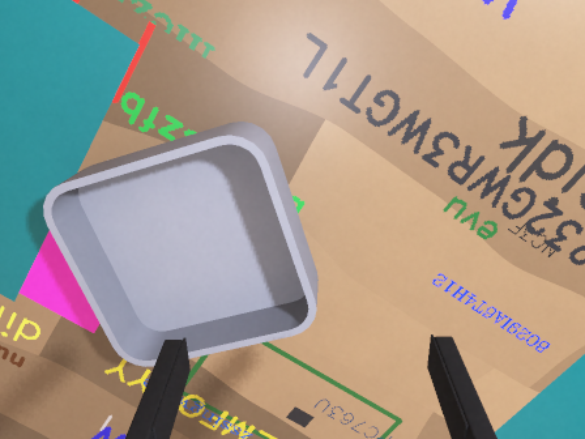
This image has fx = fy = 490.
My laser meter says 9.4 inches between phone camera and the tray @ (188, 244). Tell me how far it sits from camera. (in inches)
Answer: 9.4
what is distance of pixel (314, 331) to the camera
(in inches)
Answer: 10.1
